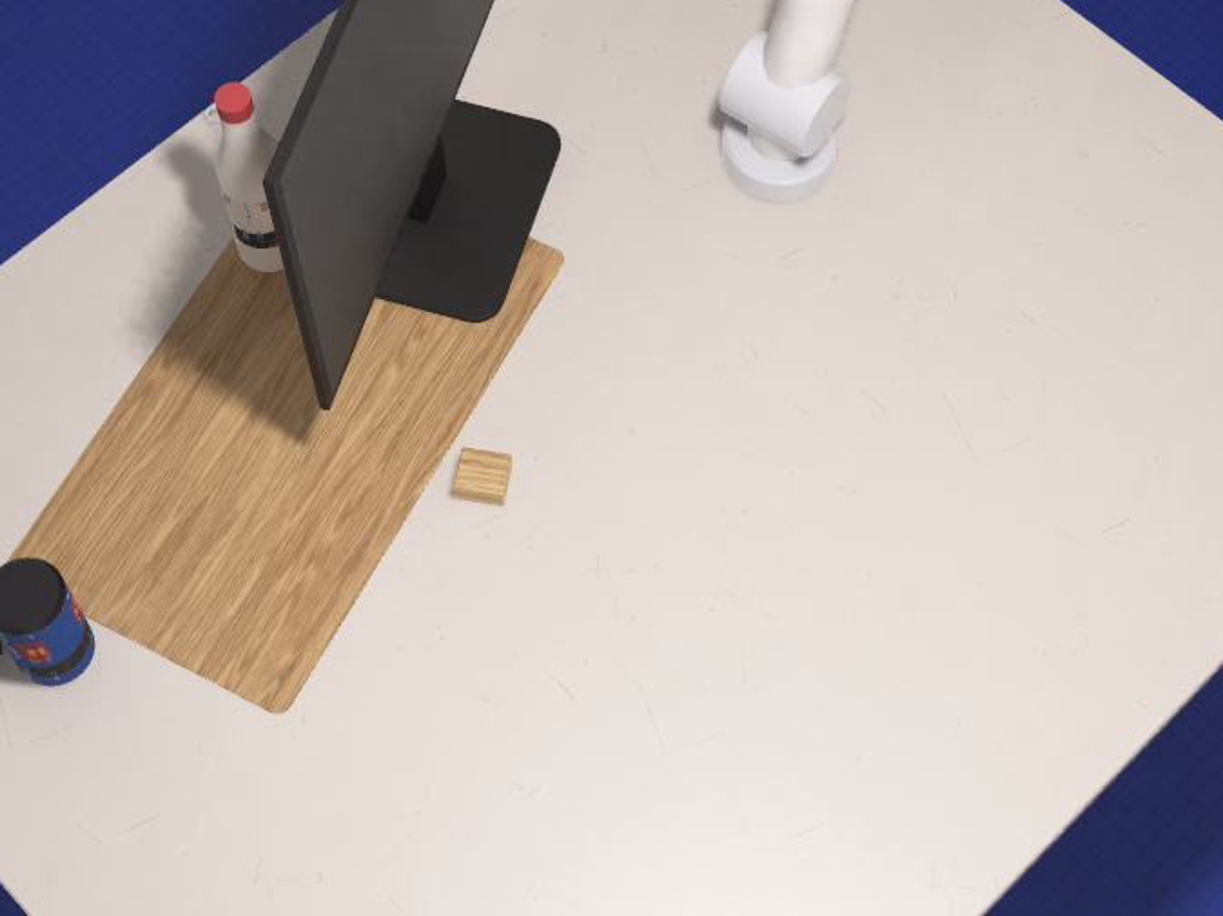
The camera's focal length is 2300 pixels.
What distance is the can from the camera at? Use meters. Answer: 1.79 metres
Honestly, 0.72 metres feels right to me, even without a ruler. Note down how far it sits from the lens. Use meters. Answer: 1.79 metres
